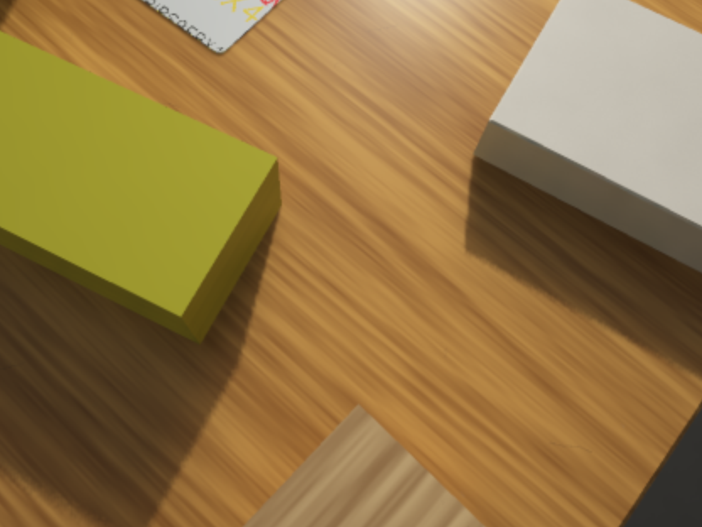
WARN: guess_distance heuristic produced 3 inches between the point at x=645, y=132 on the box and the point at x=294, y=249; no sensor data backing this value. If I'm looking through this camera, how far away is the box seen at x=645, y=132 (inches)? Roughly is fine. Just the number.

8

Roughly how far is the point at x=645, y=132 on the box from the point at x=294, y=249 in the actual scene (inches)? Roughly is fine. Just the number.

5

